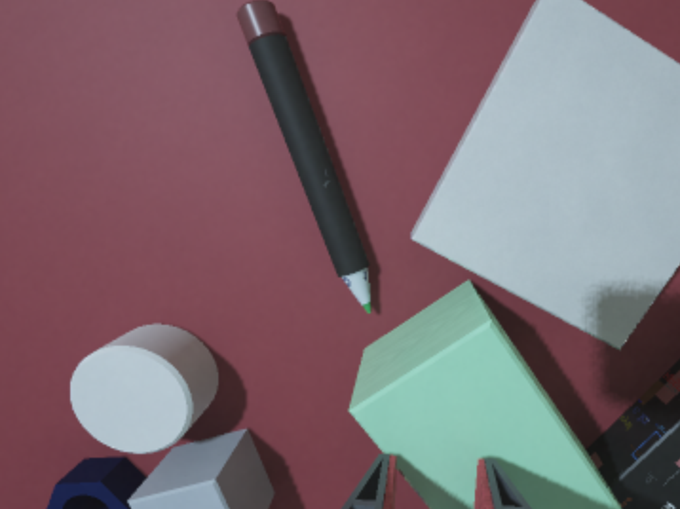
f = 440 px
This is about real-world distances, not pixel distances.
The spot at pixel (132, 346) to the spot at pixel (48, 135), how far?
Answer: 0.084 metres
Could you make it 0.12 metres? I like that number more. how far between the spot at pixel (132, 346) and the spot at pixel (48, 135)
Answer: 0.084 metres
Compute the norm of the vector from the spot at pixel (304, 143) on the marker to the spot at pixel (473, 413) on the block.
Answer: 0.106 metres
